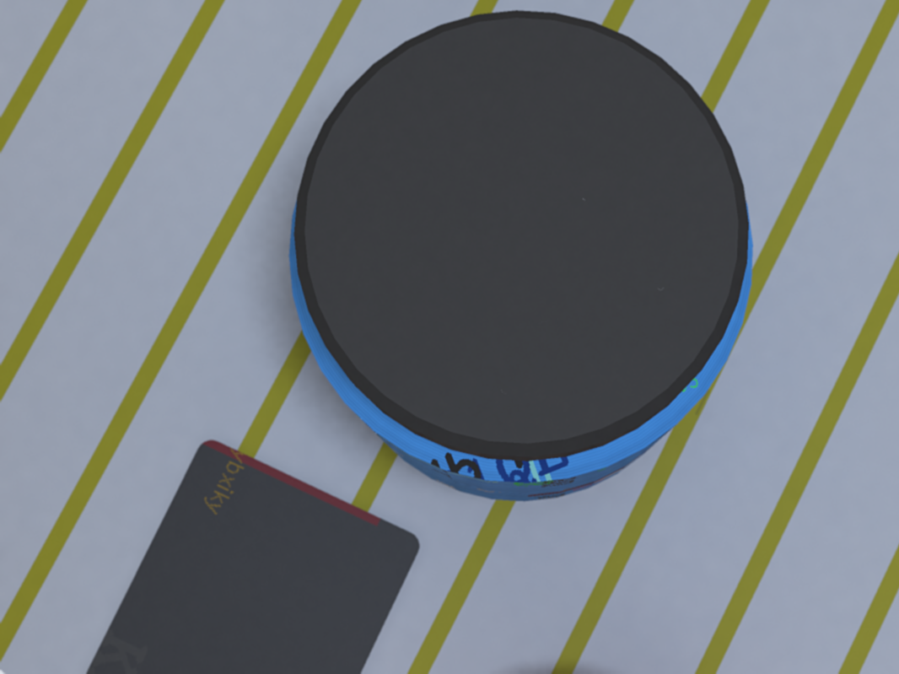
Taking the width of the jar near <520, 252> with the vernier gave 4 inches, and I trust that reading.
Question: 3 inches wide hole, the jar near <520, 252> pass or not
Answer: nope

